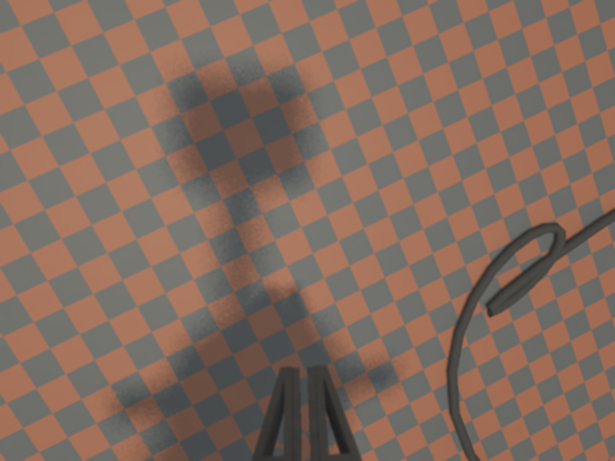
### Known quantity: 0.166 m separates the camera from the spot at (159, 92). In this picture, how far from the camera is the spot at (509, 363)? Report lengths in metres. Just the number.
0.21

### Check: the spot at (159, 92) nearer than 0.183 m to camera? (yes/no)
Yes

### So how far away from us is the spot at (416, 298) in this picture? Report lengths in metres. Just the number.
0.197

